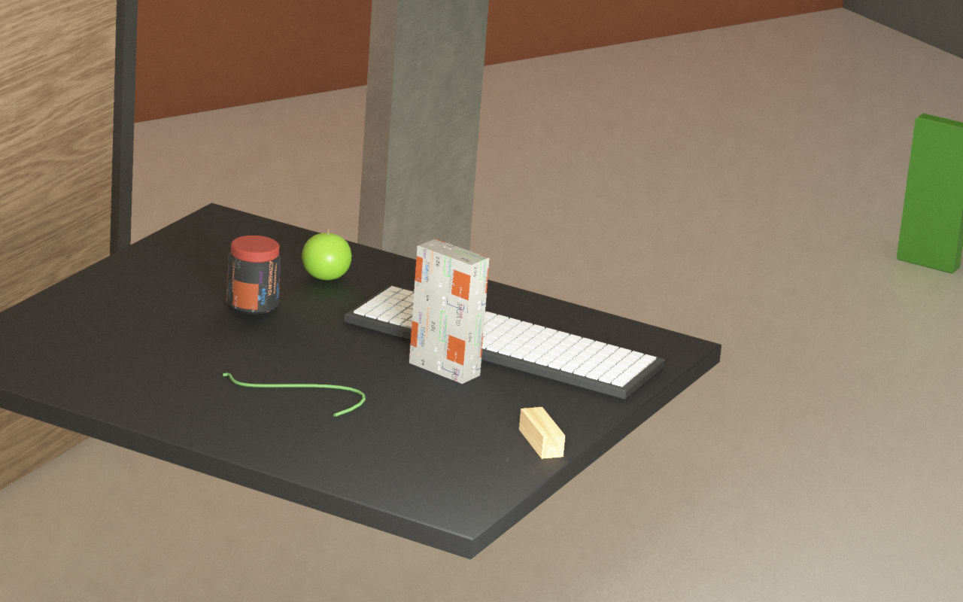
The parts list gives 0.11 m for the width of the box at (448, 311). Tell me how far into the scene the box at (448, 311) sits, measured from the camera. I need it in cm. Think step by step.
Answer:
Physical span ≈ 11.0 cm, as given
Edges: (413, 308), (484, 314)
Span in pixels = √((484 - 413)² + (314 - 308)²) = 71 px
Focal length ≈ 3050 px
Distance from the camera = focal length · physical span / span in pixels = 3050 · 11.0 / 71 = 472.5 cm
